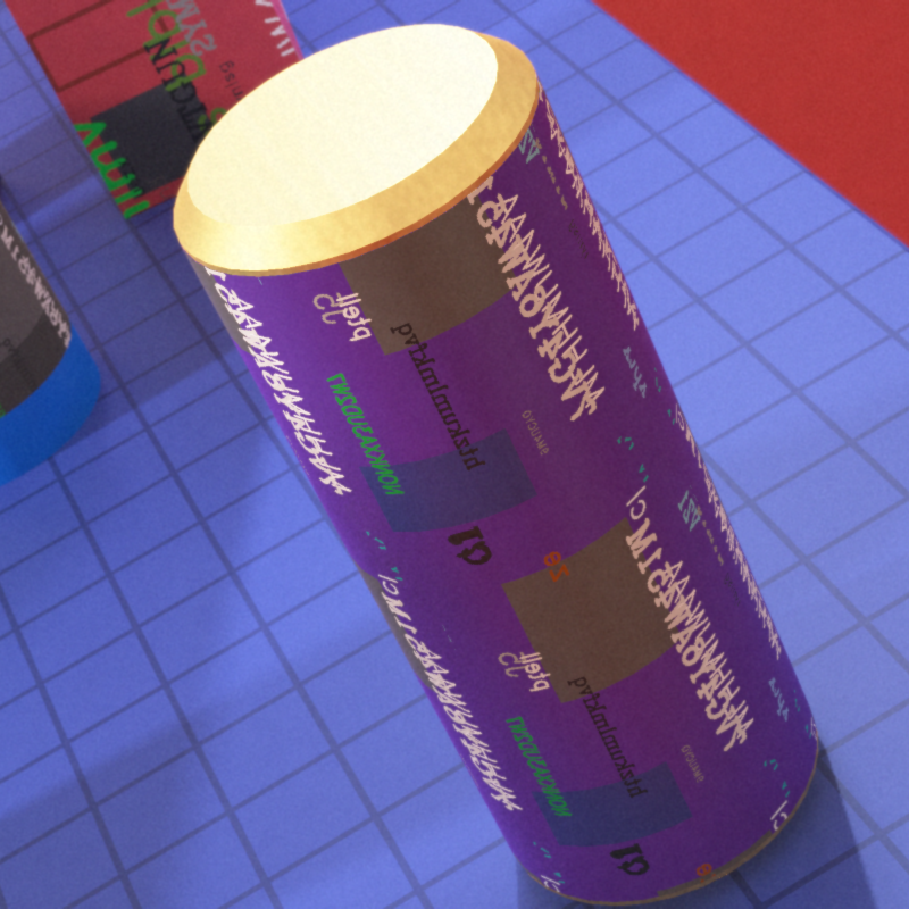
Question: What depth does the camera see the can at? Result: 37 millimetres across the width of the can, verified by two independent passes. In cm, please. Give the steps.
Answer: Physical size = 3.7 cm, as given
Endpoints: (343, 542), (676, 397)
Size in the image = √((676 − 343)² + (542 − 397)²) = 363 px
Focal length ≈ 2670 px
Distance from the camera = focal length × physical size ÷ size in the image = 2670 × 3.7 ÷ 363 = 27.2 cm
